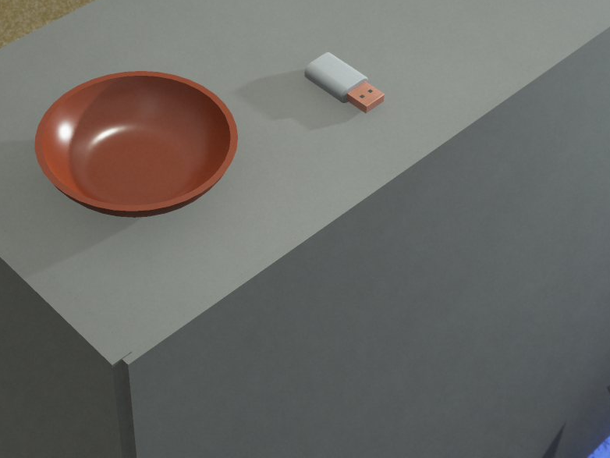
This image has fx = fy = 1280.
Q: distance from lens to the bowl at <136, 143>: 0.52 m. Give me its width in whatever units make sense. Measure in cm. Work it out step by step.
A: Depth ≈ 52.0 cm (from the question)
Opposite edges: (35, 144), (236, 144)
Span in the image = 236 - 35 = 201 px
Actual span = depth · span in the image / focal length = 52.0 · 201 / 1280 = 8.2 cm
